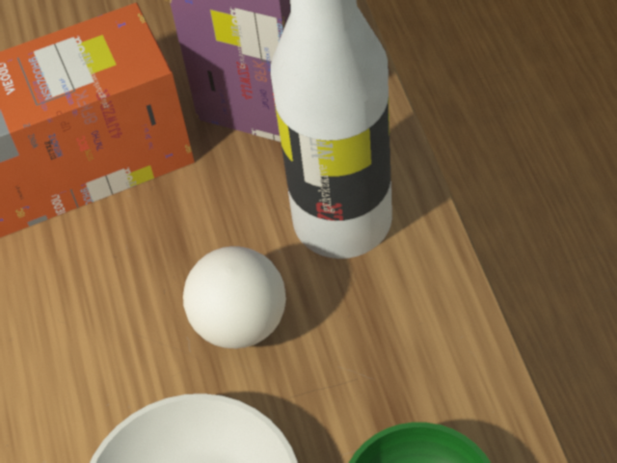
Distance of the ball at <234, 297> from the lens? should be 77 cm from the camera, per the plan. Along the camera's viewing axis, the ball at <234, 297> is 66.7 cm out.
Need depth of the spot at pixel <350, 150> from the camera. Relative to the camera, the spot at pixel <350, 150> sits at a depth of 65.1 cm.
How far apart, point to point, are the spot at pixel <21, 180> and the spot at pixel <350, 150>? In the real scene, the spot at pixel <21, 180> and the spot at pixel <350, 150> are separated by 20.5 cm, point to point.
